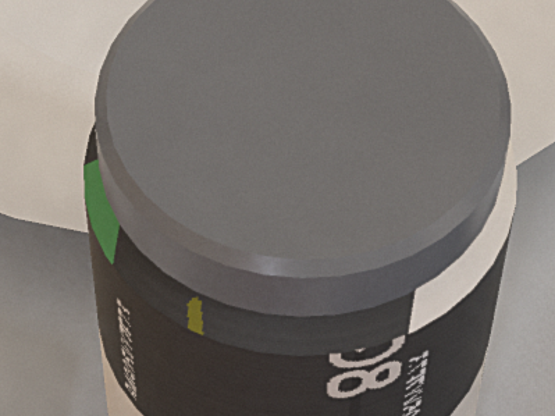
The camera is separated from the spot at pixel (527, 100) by 44.9 centimeters.
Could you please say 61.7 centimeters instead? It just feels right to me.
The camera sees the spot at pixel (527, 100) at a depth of 44.9 centimeters.
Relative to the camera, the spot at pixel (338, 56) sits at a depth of 32.7 centimeters.
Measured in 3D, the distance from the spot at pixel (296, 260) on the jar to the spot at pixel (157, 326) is 3.3 centimeters.
